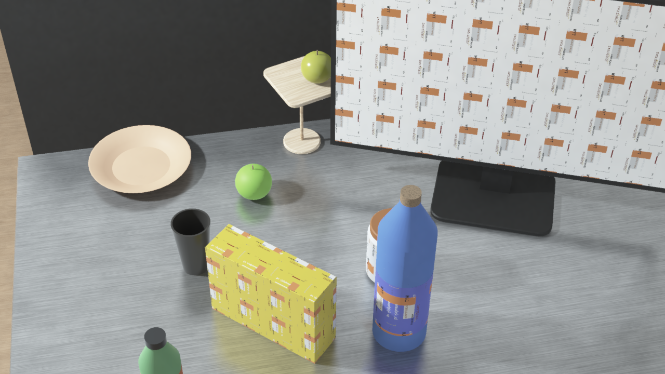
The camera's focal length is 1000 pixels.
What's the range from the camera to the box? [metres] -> 1.53 meters
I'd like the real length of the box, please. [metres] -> 0.23 meters
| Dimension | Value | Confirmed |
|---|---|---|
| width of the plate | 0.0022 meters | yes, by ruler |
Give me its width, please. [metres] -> Roughly 0.19 meters. The 0.0022 meters figure must have the wrong number or unit.
